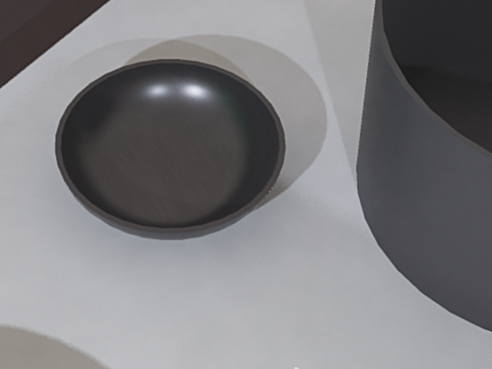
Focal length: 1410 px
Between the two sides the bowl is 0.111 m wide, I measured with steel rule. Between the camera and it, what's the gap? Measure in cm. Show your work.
Real span ≈ 11.1 cm, as given
Opposite edges: (54, 149), (284, 149)
Apparent span = 284 − 54 = 230 px
Distance from the camera = focal length × real span ÷ apparent span = 1410 × 11.1 ÷ 230 = 68.0 cm
